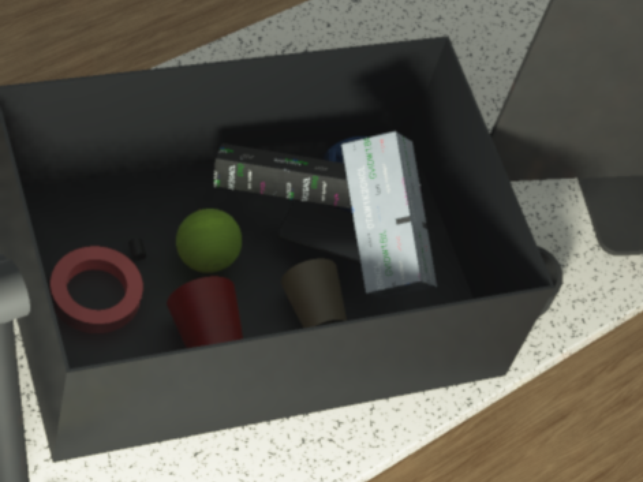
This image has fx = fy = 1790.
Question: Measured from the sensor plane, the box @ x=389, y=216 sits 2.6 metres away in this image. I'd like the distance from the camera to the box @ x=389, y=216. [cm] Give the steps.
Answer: Depth = 260.0 cm, as given
Answer: 260.0 cm
